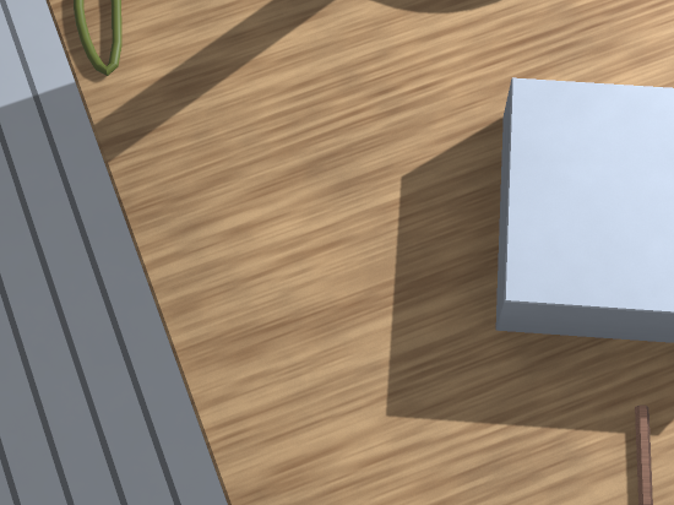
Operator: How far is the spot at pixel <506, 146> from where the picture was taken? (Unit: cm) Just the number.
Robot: 87.8
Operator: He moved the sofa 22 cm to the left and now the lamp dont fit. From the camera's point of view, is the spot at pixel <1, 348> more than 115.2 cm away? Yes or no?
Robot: Yes.
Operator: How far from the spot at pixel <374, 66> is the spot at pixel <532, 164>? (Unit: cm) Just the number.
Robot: 14.1
